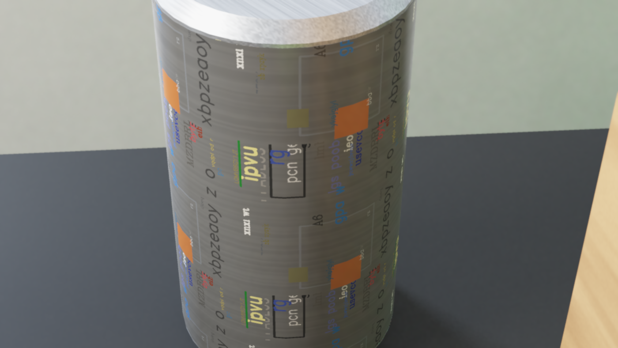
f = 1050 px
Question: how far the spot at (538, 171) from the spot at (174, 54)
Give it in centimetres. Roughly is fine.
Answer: 18cm

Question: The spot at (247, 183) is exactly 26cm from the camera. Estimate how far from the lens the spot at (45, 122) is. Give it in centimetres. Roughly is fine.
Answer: 66cm

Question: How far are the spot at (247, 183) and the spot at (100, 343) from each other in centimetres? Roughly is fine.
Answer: 9cm

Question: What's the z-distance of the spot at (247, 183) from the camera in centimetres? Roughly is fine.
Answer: 26cm

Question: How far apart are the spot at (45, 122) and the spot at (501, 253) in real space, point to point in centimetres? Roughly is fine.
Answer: 39cm

